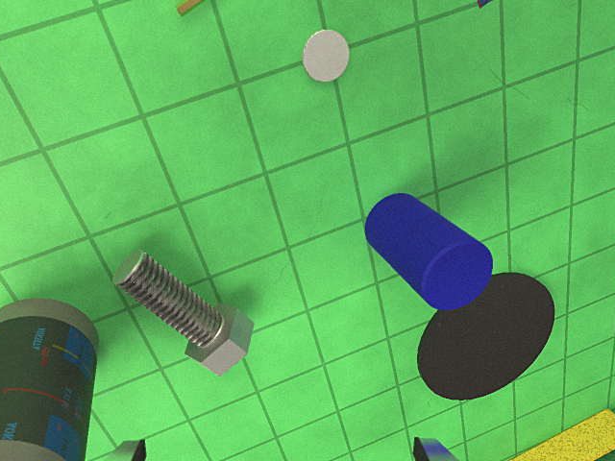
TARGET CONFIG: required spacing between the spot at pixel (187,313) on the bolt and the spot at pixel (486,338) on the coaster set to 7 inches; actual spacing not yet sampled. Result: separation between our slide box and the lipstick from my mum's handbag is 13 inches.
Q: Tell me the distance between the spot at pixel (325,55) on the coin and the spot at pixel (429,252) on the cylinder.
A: ~3.8 inches.
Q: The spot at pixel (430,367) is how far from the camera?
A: ~12.3 inches.
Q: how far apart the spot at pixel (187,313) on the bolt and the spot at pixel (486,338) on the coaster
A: ~8 inches.
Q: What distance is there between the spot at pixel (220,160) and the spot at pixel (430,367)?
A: ~7.7 inches.
